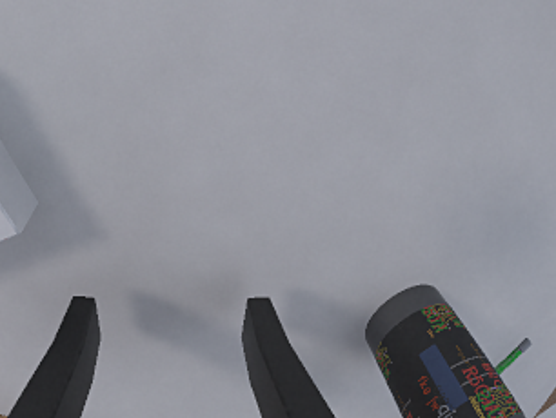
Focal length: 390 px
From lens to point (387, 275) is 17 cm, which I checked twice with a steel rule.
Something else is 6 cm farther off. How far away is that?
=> 23 cm
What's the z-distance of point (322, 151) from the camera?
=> Roughly 13 cm
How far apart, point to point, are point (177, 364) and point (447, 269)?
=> Roughly 13.8 cm
